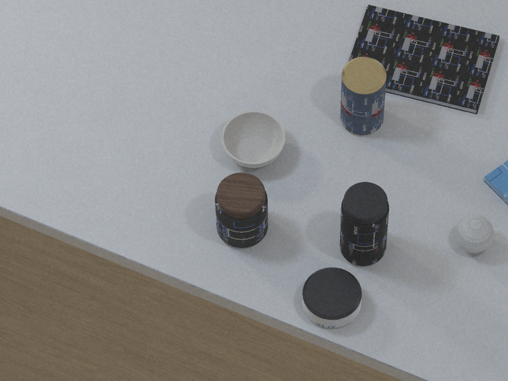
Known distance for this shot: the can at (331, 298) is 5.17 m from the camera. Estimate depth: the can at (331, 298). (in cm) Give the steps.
Depth = 517.0 cm (given)
Answer: 517.0 cm
